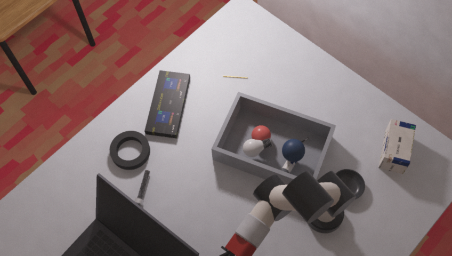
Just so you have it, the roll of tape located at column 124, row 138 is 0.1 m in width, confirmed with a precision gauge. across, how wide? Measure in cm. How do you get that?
Actual span ~ 10.0 cm (from the question)
No estimate is needed, so the answer is 10.0 cm.
